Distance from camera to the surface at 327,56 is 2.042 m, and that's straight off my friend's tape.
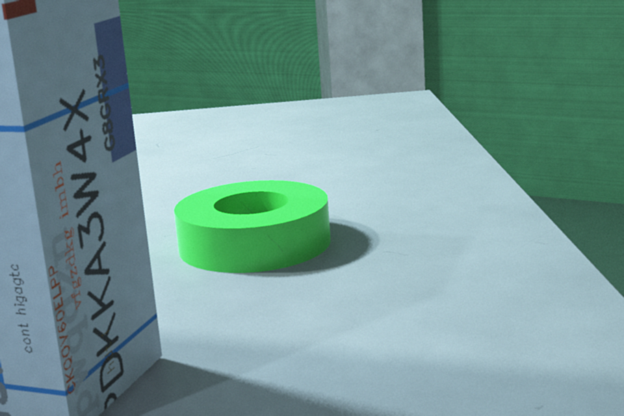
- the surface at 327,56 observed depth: 2.042 m
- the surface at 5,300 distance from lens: 0.209 m
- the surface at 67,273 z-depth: 0.211 m
